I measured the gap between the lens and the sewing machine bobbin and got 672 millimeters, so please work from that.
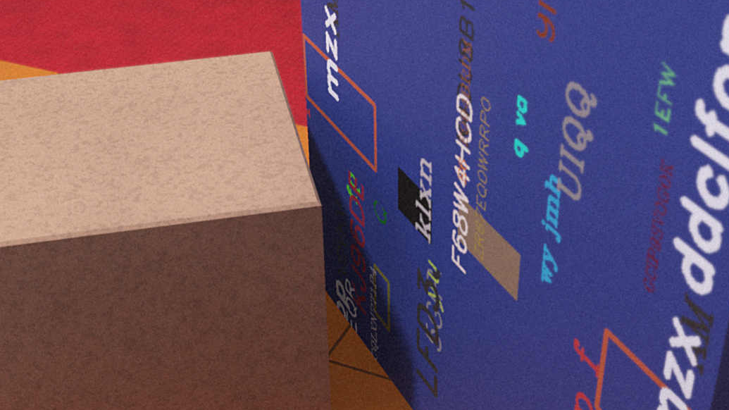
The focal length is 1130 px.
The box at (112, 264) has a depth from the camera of 247 millimeters.
